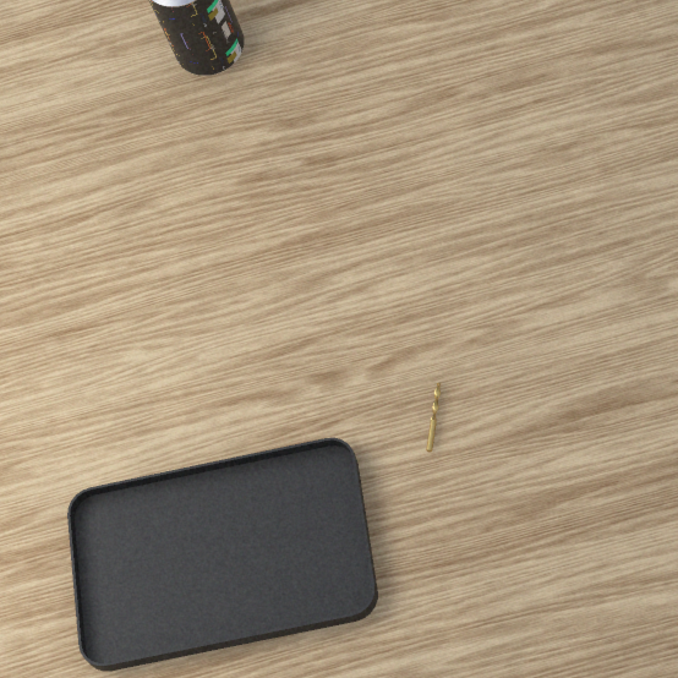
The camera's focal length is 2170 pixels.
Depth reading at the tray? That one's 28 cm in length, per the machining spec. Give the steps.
Physical size = 28.0 cm (from the question)
Edges: (73, 583), (366, 524)
Apparent size = √((366 - 73)² + (583 - 524)²) = 299 px
Depth = focal length · physical size / apparent size = 2170 · 28.0 / 299 = 203.2 cm
